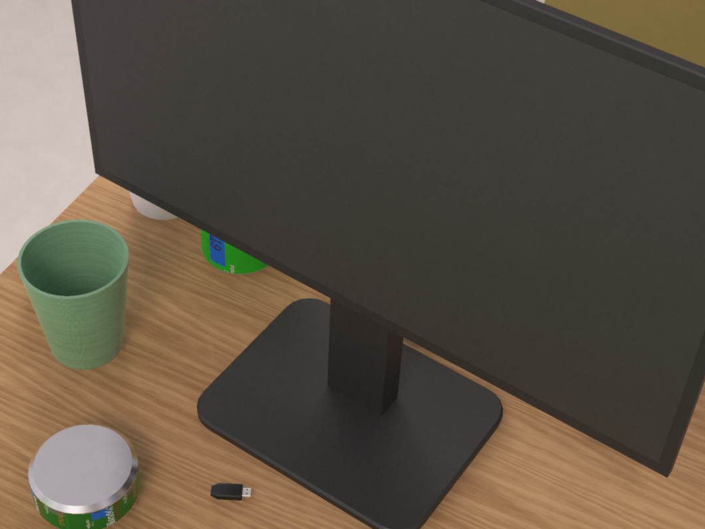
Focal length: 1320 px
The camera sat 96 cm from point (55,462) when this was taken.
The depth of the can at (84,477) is 95.2 cm.
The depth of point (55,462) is 96 cm.
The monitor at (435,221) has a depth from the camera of 84 cm.
